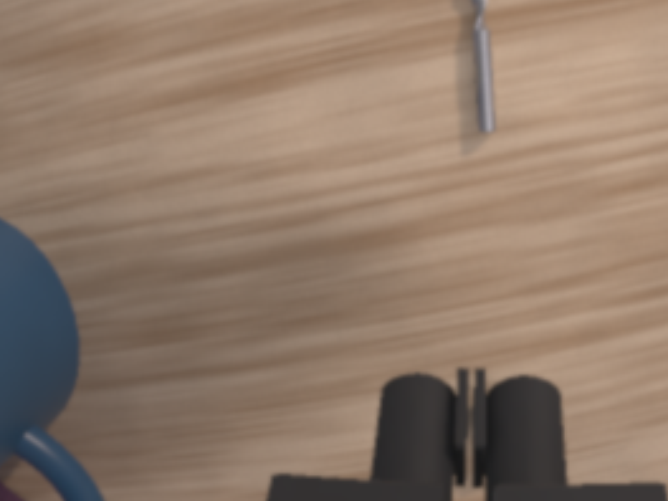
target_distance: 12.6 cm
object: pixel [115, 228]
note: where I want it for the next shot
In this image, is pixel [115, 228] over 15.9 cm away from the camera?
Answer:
yes
